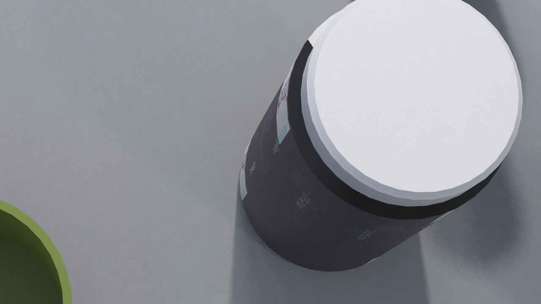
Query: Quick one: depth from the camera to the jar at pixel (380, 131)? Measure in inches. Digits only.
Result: 15.2
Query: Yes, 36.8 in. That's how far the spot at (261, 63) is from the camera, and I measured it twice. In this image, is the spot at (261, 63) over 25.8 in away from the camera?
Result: yes
